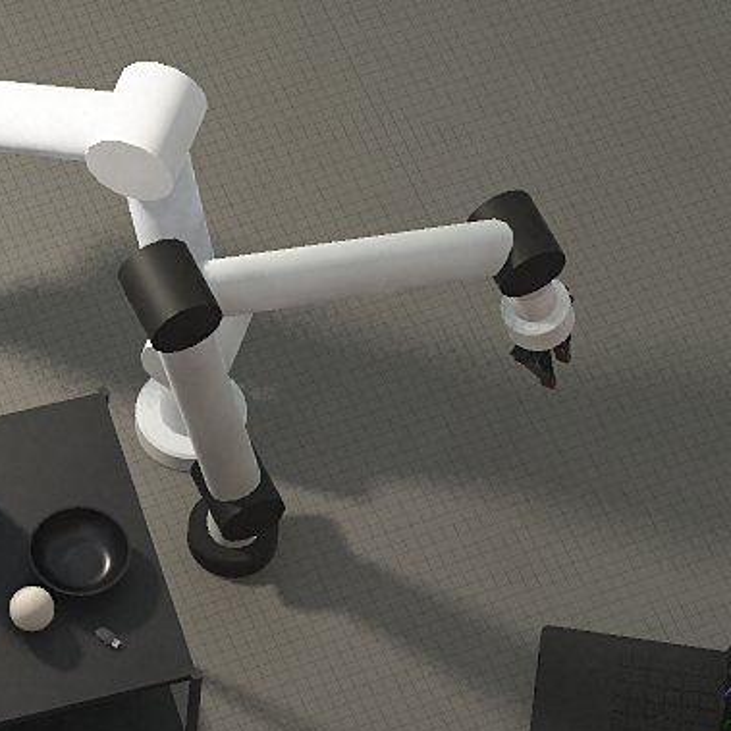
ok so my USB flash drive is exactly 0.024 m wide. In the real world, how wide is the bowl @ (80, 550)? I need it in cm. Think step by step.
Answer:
Depth ≈ 371.2 cm
Opposite edges: (27, 550), (130, 550)
Size in the image = 130 − 27 = 103 px
Focal length ≈ 3880 px
Real size = depth × size in the image / focal length = 371.2 × 103 / 3880 = 9.9 cm
